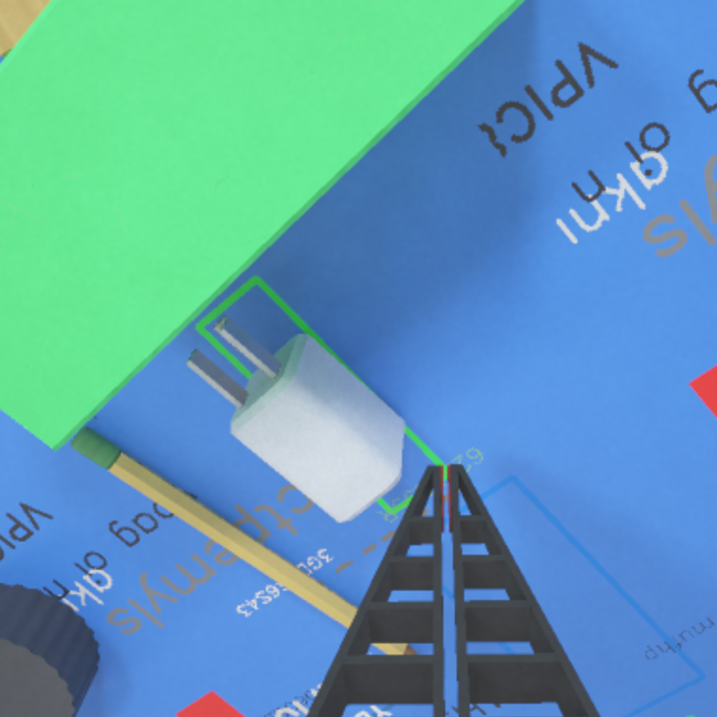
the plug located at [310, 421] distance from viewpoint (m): 0.2
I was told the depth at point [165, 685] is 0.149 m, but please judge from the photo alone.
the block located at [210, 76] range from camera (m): 0.125
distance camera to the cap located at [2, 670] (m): 0.264
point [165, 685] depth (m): 0.291
